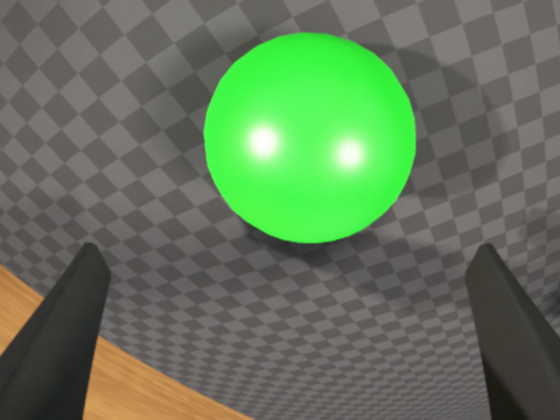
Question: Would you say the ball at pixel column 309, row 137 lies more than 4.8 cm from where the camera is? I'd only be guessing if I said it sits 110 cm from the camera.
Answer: yep

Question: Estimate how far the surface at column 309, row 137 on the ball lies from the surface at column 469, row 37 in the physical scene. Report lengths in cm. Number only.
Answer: 6.4

